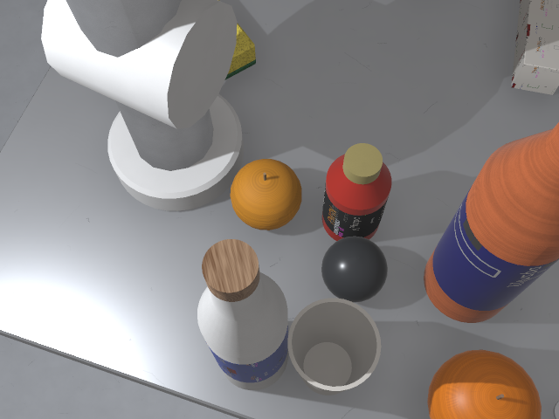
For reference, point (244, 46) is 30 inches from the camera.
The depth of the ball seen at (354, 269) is 24 inches.
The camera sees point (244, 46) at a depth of 30 inches.
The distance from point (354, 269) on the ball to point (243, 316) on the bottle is 8 inches.
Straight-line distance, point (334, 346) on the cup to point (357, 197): 6 inches.
